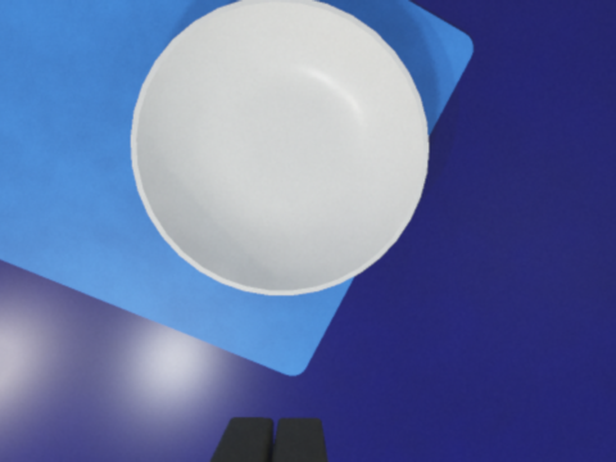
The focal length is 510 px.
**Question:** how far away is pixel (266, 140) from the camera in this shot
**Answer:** ~32.6 centimetres

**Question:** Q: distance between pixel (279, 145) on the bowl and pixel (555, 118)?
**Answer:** ~18.9 centimetres

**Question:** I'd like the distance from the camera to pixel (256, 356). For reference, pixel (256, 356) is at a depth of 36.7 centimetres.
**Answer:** 36.7 centimetres

